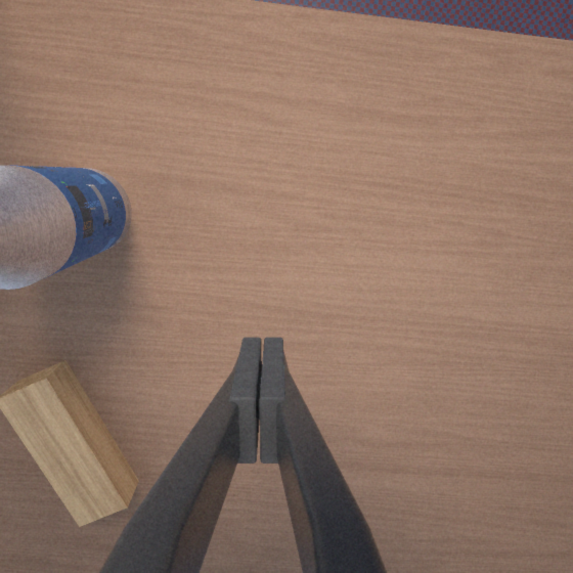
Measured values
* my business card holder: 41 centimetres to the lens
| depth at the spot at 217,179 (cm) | 34.1 |
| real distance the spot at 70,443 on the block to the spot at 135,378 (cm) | 6.8 |
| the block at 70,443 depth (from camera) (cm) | 35.2 |
